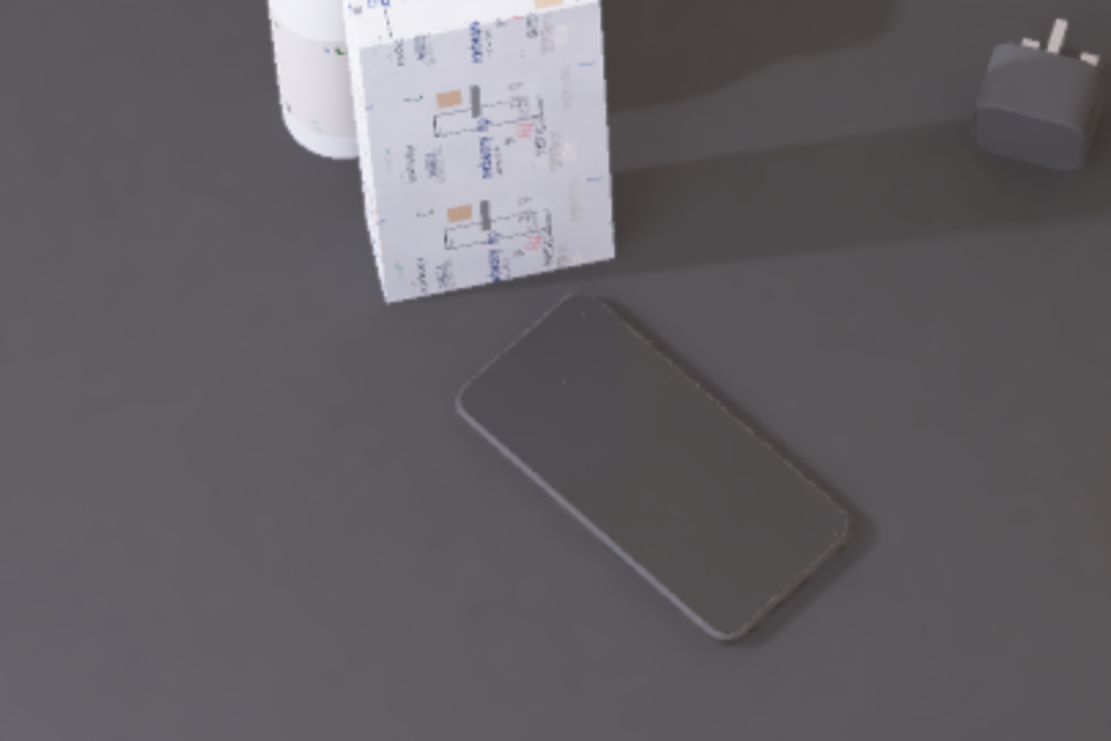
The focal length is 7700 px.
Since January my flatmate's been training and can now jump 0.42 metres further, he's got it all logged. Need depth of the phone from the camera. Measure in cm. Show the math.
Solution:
Real size: about 14.2 cm
Edge pixels: (512, 343), (797, 592)
Apparent size = sqrt((797 - 512)^2 + (592 - 343)^2) = 378 px
Distance from the camera = focal length * real size / apparent size = 7700 * 14.2 / 378 = 289.3 cm
